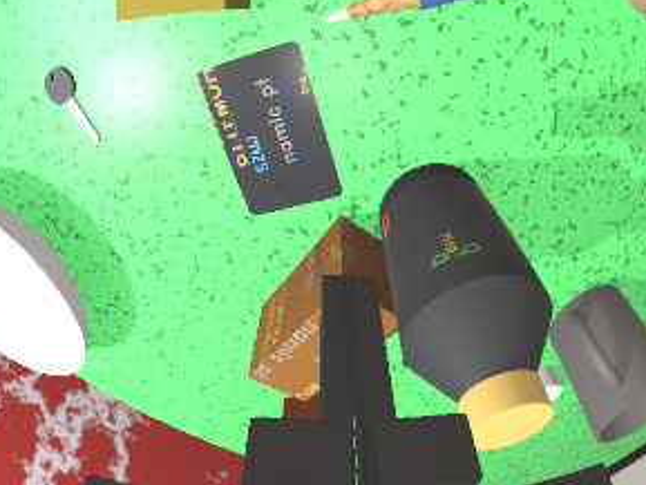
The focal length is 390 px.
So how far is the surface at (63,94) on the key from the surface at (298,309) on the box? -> 17.8 cm
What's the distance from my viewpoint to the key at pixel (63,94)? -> 17.3 cm
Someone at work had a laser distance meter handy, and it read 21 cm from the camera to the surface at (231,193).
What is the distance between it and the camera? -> 21 cm
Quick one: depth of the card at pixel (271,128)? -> 18.7 cm
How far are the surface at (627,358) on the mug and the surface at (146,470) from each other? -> 63.2 cm
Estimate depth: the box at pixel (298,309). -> 19.6 cm
